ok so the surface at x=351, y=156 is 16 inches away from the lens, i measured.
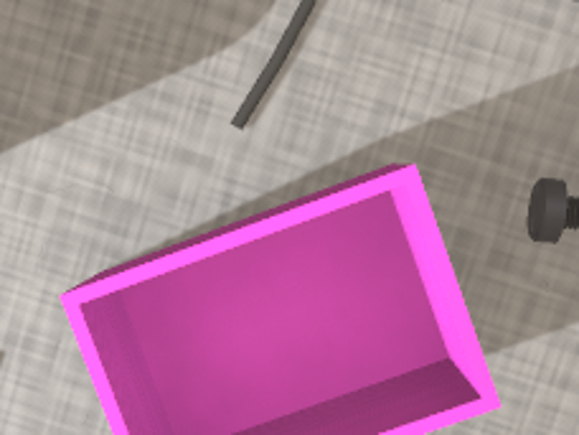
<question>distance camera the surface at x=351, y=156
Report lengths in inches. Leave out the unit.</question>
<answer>16</answer>
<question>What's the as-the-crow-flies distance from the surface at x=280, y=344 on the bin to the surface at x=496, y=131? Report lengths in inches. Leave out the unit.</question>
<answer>4</answer>
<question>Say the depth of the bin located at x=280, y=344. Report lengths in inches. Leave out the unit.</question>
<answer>16</answer>
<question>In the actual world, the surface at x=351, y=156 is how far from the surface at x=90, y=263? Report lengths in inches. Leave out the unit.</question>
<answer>4</answer>
